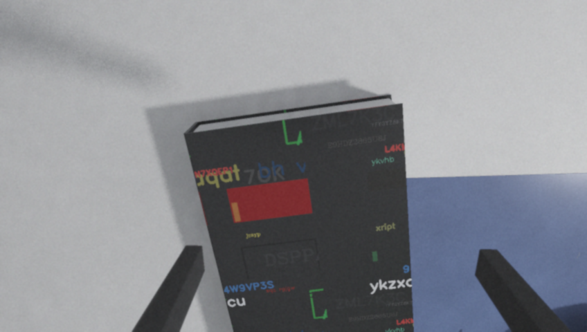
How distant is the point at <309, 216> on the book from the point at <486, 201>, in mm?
Somewhere around 118 mm.
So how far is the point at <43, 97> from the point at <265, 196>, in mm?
About 144 mm apart.
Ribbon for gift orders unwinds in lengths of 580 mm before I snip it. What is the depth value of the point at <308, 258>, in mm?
Close to 233 mm.
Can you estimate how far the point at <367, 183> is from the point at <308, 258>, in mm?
It comes to 59 mm.
